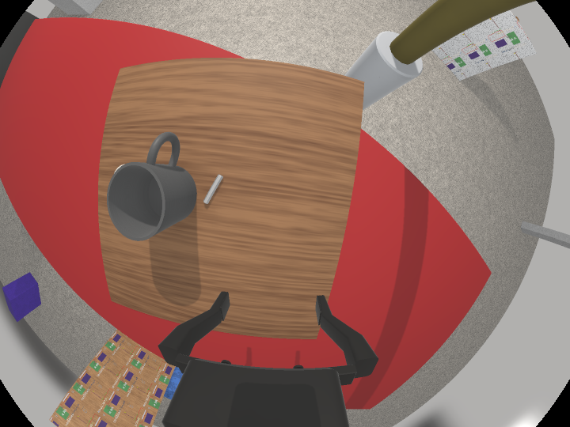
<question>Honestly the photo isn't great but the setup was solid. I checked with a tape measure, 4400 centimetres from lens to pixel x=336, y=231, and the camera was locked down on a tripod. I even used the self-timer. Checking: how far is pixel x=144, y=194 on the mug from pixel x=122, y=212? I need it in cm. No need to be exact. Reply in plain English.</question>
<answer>They're about 6 centimetres apart.</answer>
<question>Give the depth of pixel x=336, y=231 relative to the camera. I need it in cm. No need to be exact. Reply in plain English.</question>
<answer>Roughly 27 centimetres. The 4400 centimetres figure must have the wrong number or unit.</answer>
